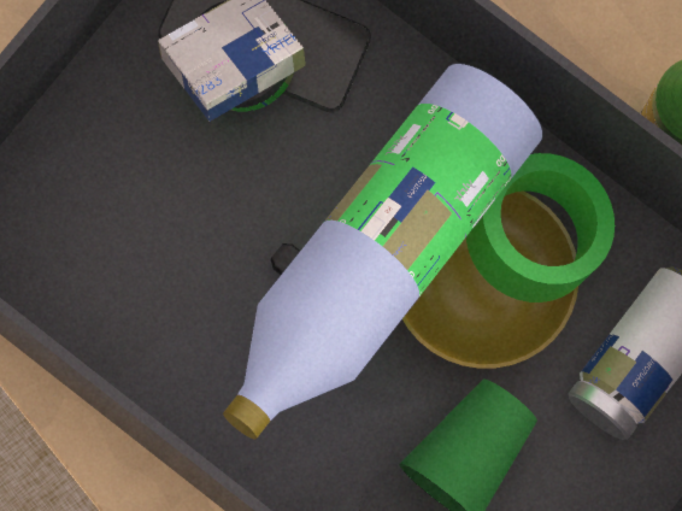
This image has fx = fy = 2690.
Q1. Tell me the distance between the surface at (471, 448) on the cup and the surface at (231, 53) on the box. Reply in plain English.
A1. Estimated: 0.35 m.

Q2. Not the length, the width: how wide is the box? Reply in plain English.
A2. It measures about 0.09 m.

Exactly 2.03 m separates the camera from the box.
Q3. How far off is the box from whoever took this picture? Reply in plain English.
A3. According to the information above, 2.03 m.

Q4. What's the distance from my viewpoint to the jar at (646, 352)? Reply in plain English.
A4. That's 2.04 m.

